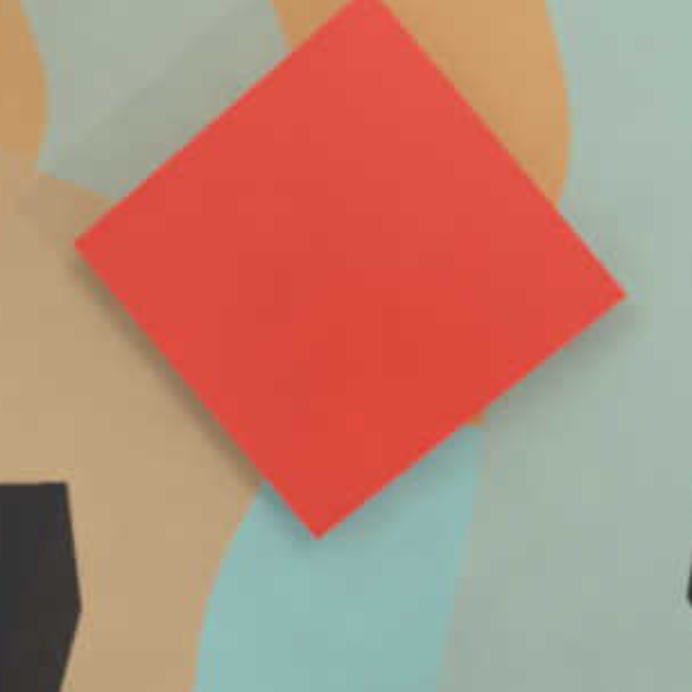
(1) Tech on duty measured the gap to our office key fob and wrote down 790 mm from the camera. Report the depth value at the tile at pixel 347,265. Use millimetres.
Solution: 195 mm
